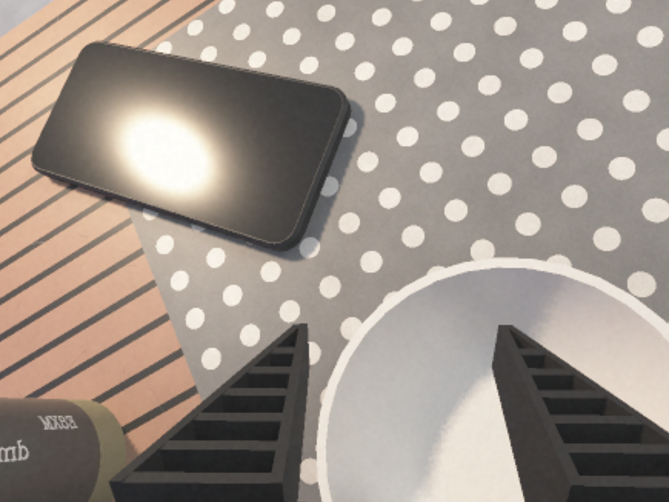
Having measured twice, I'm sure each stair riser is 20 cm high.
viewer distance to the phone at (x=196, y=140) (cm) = 24
